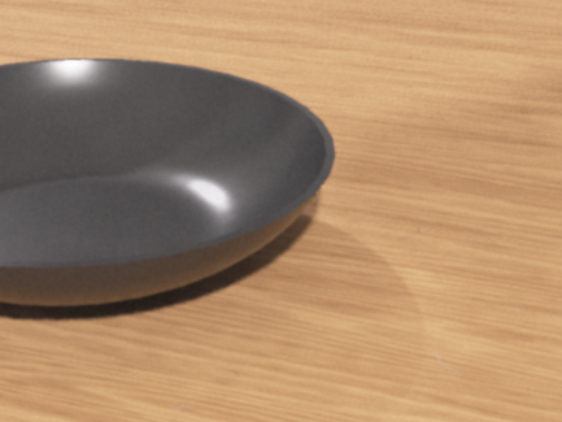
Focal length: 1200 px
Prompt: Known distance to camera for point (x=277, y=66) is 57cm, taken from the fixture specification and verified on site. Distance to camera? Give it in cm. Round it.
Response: 57cm.

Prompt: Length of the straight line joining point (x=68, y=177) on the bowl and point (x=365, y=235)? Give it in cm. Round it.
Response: 11cm.

